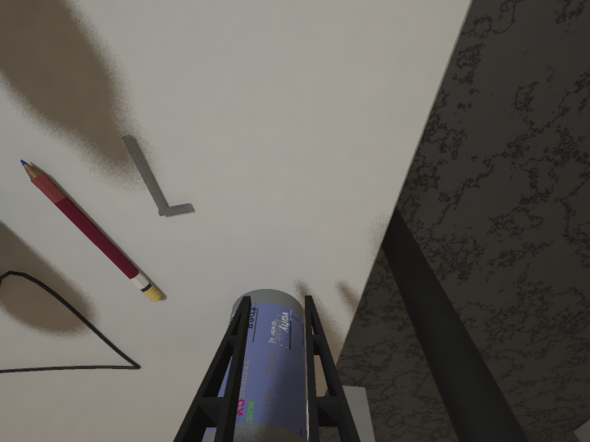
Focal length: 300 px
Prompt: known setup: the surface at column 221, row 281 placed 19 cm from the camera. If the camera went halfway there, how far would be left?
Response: 9.5 cm

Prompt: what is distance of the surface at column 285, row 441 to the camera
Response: around 12.6 cm

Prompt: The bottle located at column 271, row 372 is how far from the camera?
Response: around 14.7 cm

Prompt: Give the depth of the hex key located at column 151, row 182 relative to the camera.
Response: around 15 cm

